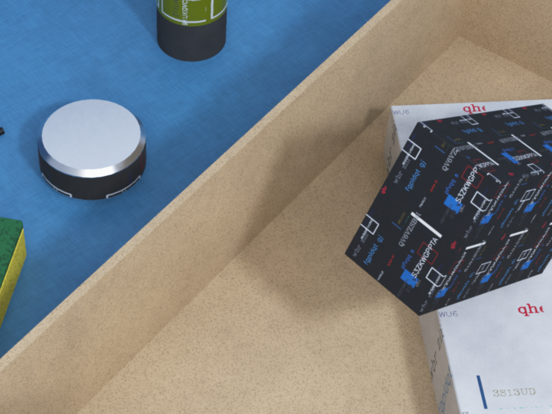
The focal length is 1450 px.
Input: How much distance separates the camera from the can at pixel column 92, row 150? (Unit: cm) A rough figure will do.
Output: The camera is 112 centimetres from the can at pixel column 92, row 150.
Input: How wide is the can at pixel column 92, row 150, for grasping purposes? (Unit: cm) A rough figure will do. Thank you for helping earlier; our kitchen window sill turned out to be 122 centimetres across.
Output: Maybe 8 centimetres.
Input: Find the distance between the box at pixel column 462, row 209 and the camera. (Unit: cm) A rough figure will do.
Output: It's about 85 centimetres away.
